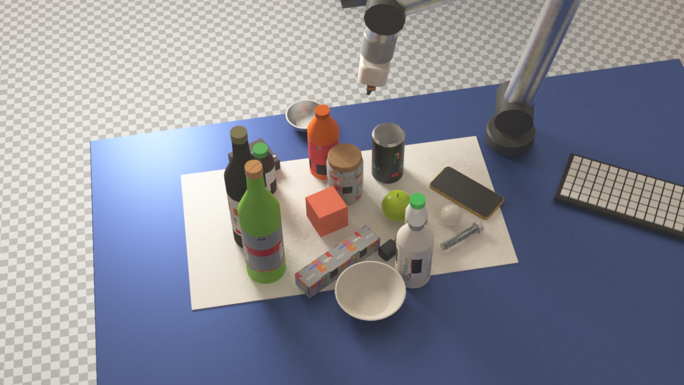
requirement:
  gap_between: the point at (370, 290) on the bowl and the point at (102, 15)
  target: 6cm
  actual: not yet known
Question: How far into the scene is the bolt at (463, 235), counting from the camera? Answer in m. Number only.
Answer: 1.94

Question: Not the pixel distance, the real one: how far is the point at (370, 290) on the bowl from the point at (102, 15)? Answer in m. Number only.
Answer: 1.96

